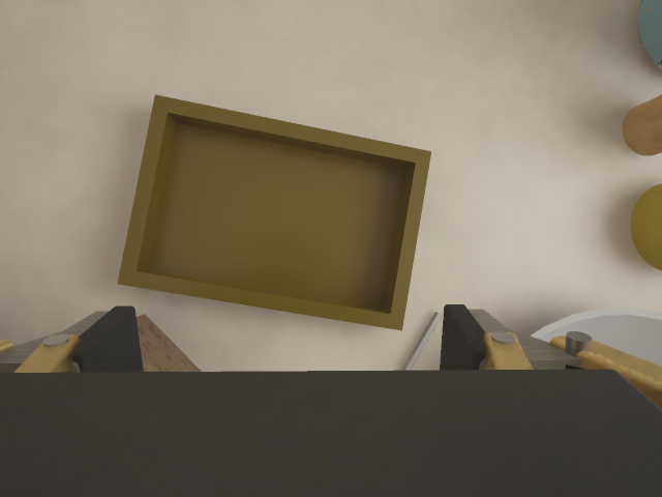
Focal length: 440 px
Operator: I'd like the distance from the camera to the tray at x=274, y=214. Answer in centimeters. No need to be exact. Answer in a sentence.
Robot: Measured from the camera, the tray at x=274, y=214 is 19 cm away.
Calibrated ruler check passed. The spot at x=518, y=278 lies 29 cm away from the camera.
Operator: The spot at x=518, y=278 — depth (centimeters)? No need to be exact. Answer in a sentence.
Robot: The camera is separated from the spot at x=518, y=278 by 29 cm.
